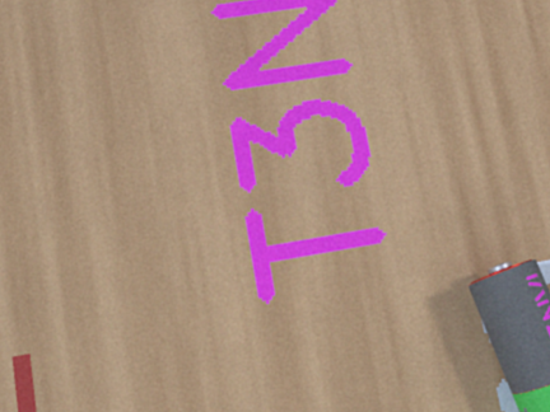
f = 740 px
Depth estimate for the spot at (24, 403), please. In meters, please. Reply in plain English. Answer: Measured from the camera, the spot at (24, 403) is 0.147 m away.
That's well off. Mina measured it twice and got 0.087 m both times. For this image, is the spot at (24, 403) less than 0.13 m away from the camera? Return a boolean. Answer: True
